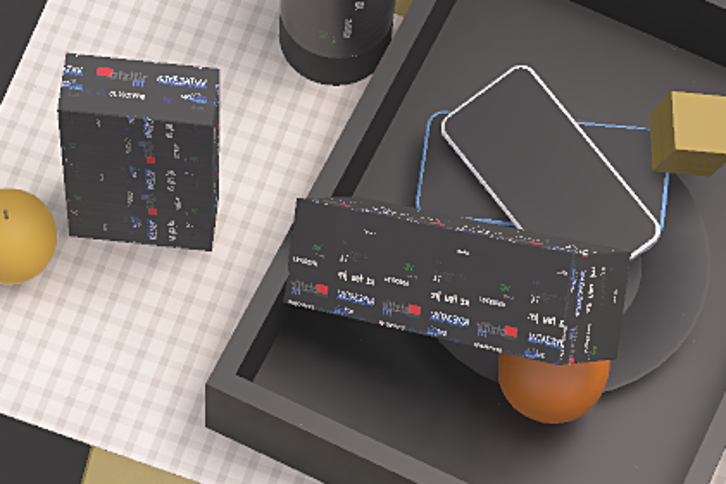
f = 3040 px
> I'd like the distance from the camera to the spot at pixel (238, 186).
2.01m
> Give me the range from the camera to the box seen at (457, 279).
1.83m
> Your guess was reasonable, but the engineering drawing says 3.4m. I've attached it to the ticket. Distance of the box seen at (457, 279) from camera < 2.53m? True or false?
False
